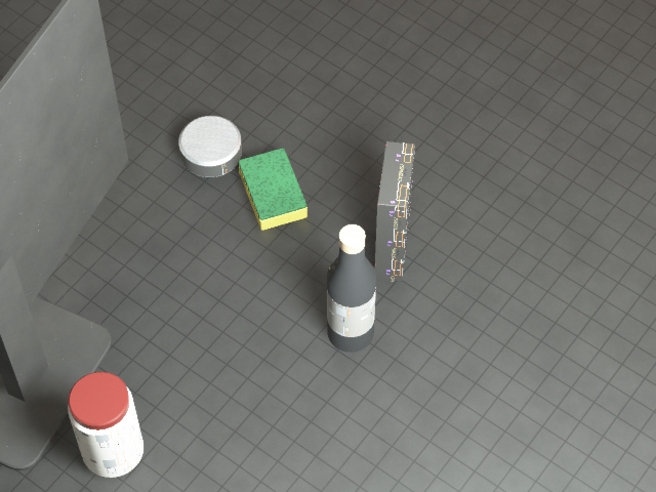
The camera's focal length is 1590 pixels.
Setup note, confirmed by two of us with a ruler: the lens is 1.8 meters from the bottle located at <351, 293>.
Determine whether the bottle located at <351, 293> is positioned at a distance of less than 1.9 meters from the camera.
yes
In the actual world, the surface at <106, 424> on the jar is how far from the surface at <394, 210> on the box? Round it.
I get 0.4 meters.
